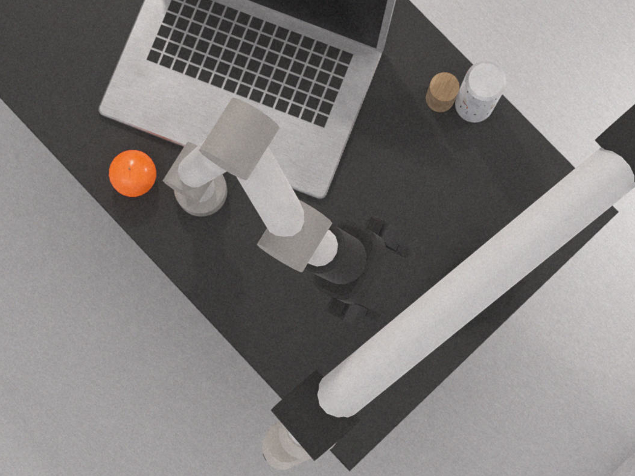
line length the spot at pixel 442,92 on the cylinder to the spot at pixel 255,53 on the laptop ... 0.9 feet
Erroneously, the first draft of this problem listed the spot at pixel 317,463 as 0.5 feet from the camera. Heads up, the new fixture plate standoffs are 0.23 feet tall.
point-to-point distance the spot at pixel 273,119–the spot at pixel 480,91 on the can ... 1 foot
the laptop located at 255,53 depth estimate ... 6.2 feet
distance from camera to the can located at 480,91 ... 5.8 feet
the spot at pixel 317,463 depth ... 8 feet
